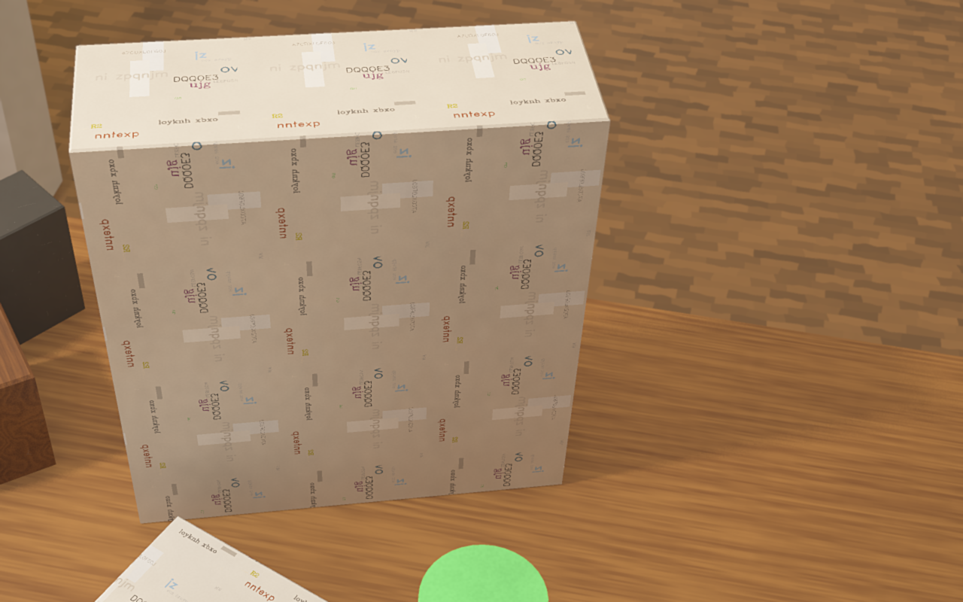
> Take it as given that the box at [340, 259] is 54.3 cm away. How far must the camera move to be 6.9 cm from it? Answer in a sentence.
Going by the figure you gave, it's 47.4 cm.
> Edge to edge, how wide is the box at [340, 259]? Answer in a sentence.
The physical width of the box at [340, 259] comes out to 18.3 cm.
